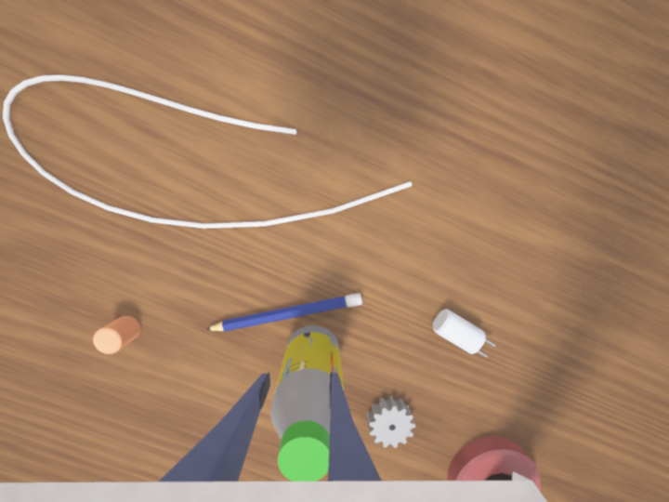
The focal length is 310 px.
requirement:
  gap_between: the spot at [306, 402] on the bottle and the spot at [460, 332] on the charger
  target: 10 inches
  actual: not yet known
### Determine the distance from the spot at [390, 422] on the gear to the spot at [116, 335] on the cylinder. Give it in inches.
10.2 inches

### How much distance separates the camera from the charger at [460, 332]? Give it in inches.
11 inches

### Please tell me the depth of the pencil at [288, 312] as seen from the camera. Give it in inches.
11.1 inches

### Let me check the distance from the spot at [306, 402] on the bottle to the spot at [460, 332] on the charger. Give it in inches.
6.2 inches

